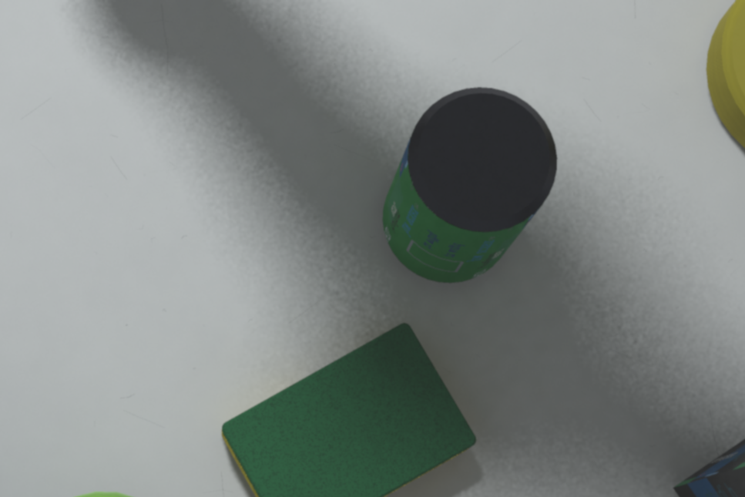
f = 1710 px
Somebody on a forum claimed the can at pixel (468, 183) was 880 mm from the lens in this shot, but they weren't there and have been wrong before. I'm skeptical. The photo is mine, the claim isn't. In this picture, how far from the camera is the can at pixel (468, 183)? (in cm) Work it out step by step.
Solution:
True size ≈ 6.3 cm
Endpoints: (402, 157), (534, 214)
Size in the image = sqrt((534 - 402)^2 + (214 - 157)^2) = 144 px
Depth = focal length * true size / size in the image = 1710 * 6.3 / 144 = 74.8 cm
